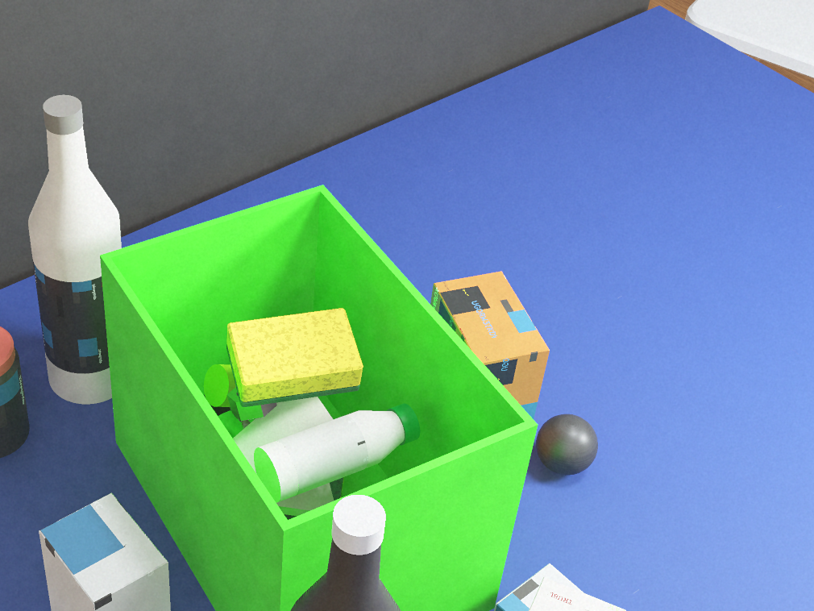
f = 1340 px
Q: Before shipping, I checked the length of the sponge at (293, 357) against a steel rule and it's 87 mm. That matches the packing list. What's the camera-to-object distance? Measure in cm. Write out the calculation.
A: True span = 8.7 cm (your figure)
Endpoints: (231, 365), (356, 348)
Apparent span = √((356 - 231)² + (365 - 348)²) = 126 px
Distance from the camera = focal length × true span / apparent span = 1340 × 8.7 / 126 = 92.5 cm
